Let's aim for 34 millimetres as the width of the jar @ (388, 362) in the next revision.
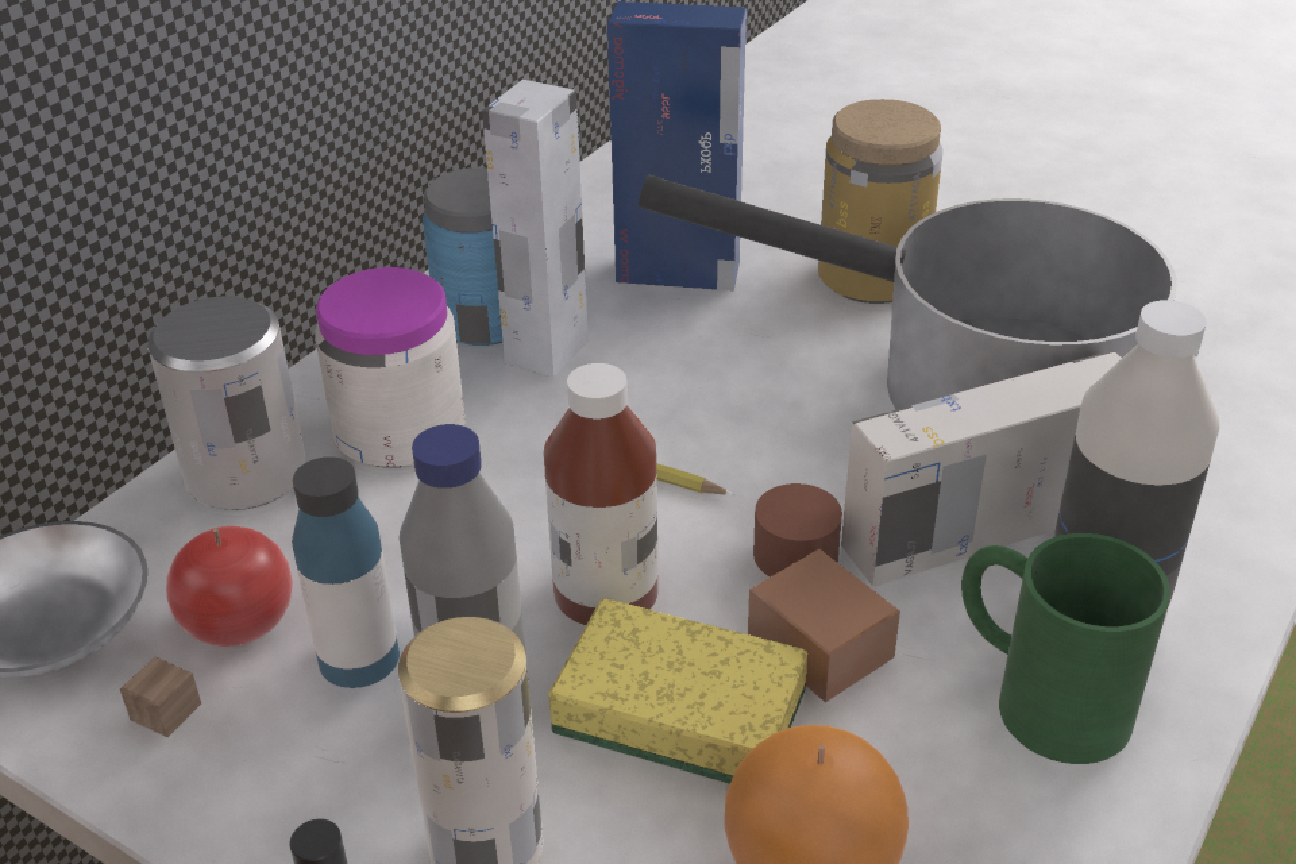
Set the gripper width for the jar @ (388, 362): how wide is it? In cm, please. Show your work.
Distance from the camera ≈ 89.5 cm
Endpoints: (323, 378), (456, 356)
Span in pixels = √((456 - 323)² + (378 - 356)²) = 135 px
Focal length ≈ 1490 px
Real span = distance from the camera × span in pixels / focal length = 89.5 × 135 / 1490 = 8.1 cm
